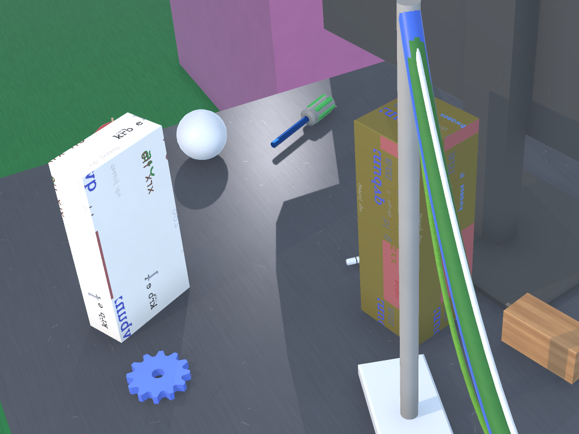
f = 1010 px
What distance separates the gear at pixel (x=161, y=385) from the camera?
The distance between the lens and the gear at pixel (x=161, y=385) is 865 millimetres.
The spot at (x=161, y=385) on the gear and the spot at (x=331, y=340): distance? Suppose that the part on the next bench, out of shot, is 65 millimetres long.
Taking depth into account, the spot at (x=161, y=385) on the gear and the spot at (x=331, y=340) are 155 millimetres apart.
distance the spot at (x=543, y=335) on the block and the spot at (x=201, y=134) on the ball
The 3D distance between the spot at (x=543, y=335) on the block and the spot at (x=201, y=134) on the ball comes to 452 millimetres.
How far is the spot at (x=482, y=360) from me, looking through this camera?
The spot at (x=482, y=360) sits 546 millimetres from the camera.
